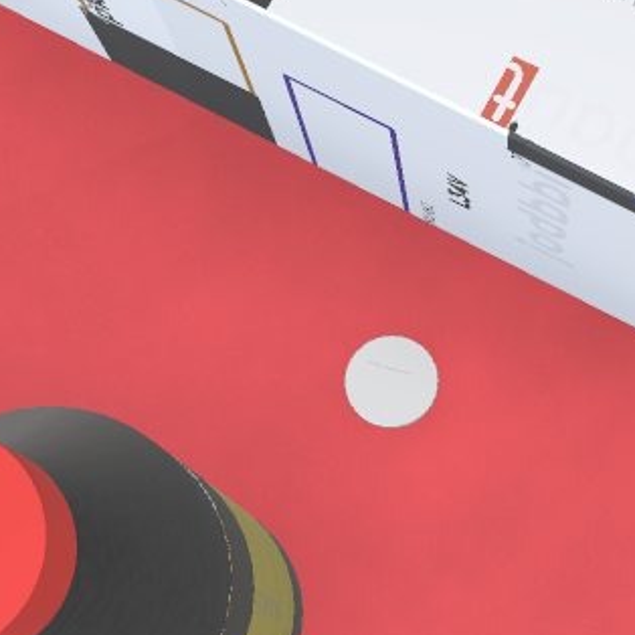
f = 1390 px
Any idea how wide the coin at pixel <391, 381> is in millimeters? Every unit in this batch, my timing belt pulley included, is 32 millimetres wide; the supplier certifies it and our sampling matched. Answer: about 22 mm
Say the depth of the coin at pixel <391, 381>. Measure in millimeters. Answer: about 325 mm
